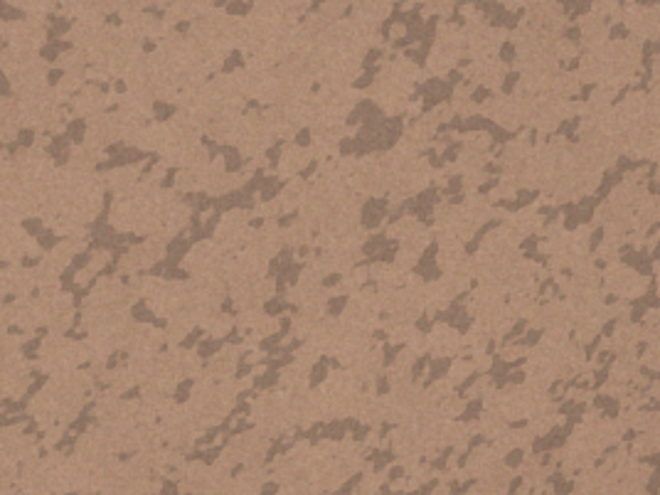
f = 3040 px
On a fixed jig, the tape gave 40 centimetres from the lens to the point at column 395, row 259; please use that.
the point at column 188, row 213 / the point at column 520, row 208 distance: 5 centimetres.
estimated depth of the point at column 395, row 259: 40 centimetres.
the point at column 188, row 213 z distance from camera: 38 centimetres.
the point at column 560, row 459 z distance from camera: 44 centimetres.
